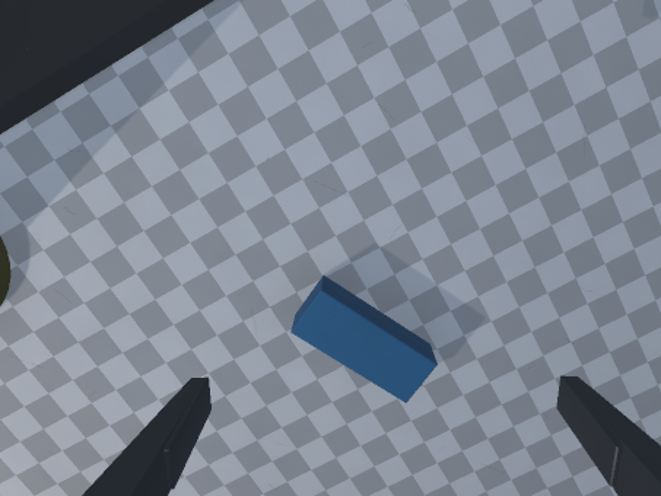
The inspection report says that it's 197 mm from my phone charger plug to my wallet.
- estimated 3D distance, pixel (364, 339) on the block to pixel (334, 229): 65 mm
